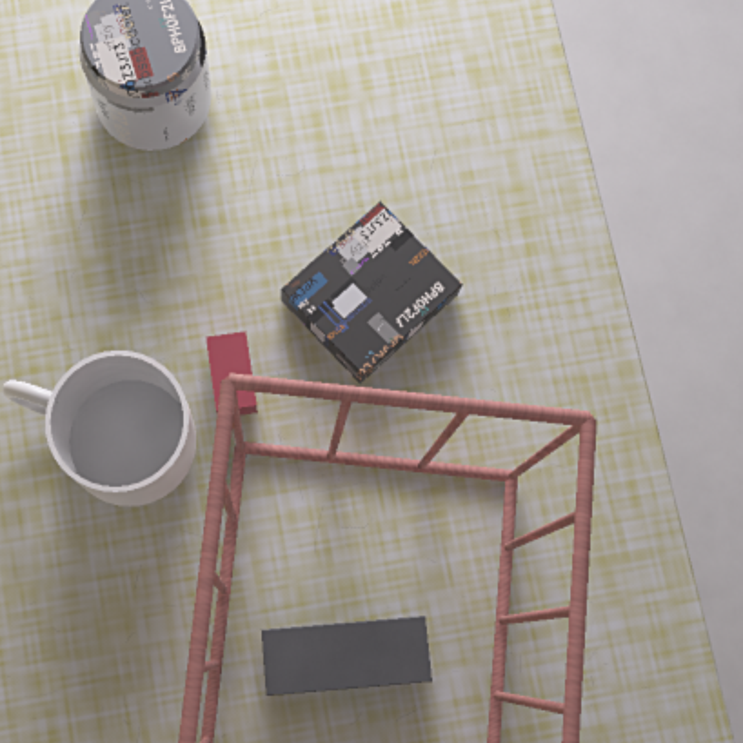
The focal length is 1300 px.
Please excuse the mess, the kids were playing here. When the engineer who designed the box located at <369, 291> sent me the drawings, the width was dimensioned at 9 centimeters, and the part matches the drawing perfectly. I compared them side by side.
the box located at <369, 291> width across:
9 centimeters
